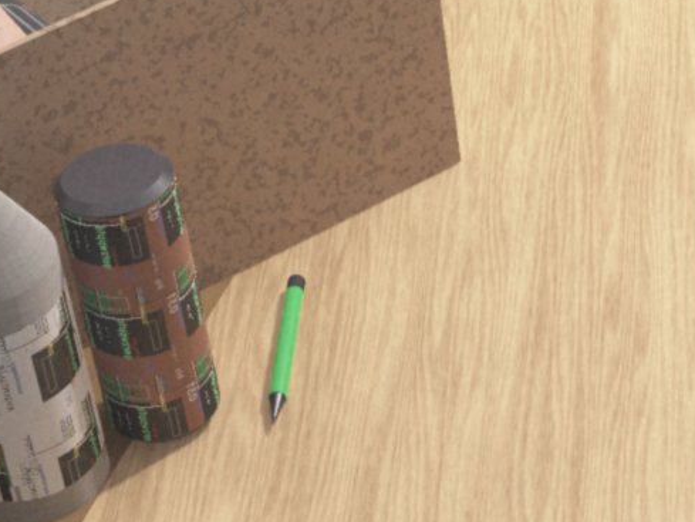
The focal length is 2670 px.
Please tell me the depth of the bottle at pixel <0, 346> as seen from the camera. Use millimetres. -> about 1114 millimetres
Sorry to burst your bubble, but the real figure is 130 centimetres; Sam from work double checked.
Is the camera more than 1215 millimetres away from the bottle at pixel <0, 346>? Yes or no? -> yes
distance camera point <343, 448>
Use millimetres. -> about 1388 millimetres
